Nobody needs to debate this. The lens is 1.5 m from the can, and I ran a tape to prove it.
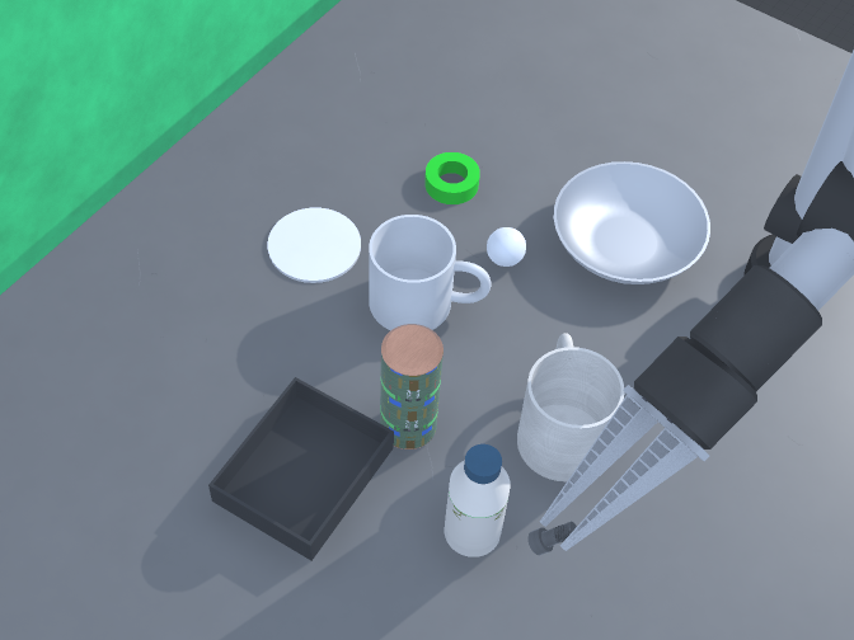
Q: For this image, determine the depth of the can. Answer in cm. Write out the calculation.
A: Depth = 150.0 cm, as given
There's nothing to calculate: the depth is 150.0 cm.
